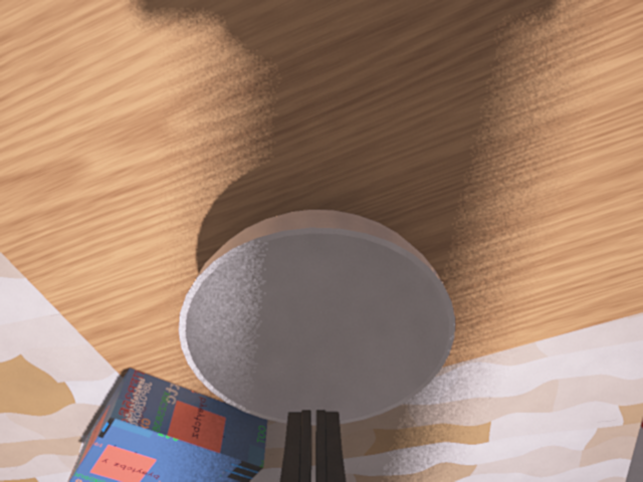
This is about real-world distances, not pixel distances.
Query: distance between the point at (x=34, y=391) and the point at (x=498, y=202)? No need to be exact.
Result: Roughly 0.35 meters.
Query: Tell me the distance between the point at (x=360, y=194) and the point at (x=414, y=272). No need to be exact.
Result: Roughly 0.05 meters.
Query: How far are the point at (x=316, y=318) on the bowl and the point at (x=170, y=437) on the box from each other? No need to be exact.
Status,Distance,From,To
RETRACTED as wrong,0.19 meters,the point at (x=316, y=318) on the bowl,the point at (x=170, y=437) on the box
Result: Roughly 0.13 meters.
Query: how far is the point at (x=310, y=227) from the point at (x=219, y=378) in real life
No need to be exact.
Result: Roughly 0.12 meters.
